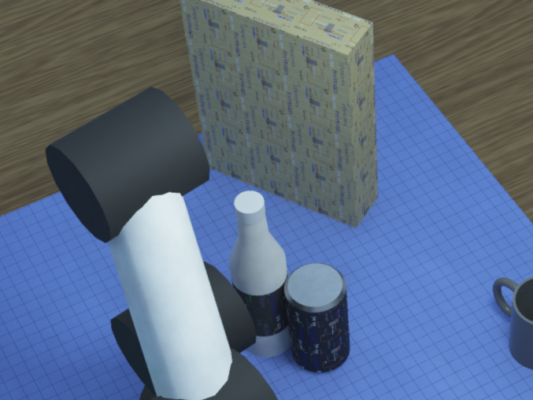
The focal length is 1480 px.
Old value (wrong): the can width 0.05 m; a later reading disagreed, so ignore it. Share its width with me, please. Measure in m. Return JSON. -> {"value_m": 0.06}
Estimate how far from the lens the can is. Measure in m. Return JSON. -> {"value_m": 1.56}
